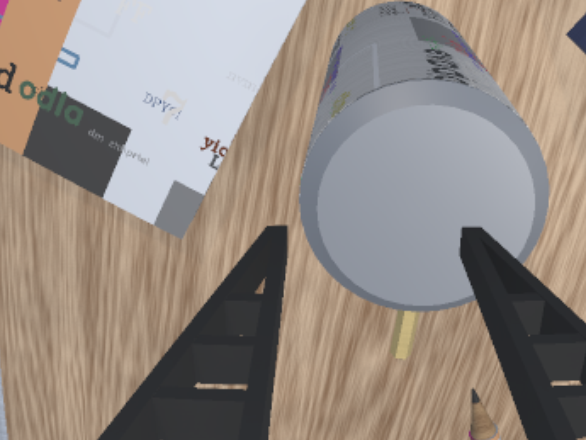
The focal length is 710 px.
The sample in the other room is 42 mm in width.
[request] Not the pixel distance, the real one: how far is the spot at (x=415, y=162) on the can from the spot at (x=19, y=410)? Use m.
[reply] 0.302 m.
